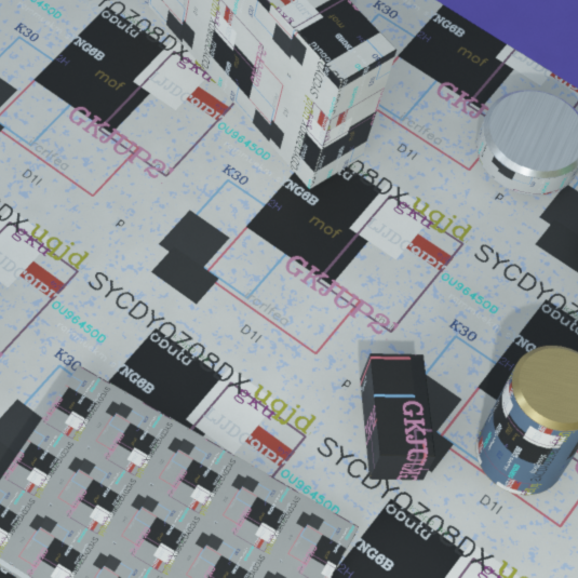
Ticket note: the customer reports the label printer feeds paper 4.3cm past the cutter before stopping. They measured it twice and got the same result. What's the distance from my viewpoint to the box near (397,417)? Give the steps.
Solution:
Actual span ~ 4.7 cm
Opposite edges: (364, 420), (429, 413)
Apparent span = sqrt((429 - 364)**2 + (420 - 413)**2) = 65 px
Focal length ~ 2040 px
Distance = focal length * actual span / apparent span = 2040 * 4.7 / 65 = 147.5 cm
